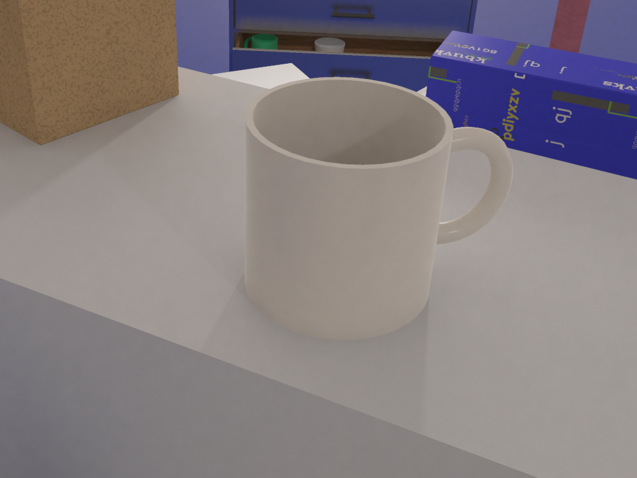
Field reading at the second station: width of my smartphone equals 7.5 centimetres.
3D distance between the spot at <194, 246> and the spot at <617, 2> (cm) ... 425.6
